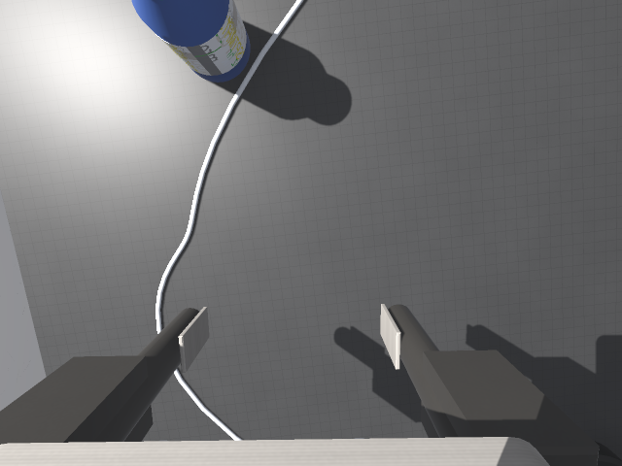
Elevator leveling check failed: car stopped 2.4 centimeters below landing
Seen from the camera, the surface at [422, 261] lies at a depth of 25.5 centimeters.
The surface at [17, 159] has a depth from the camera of 24.4 centimeters.
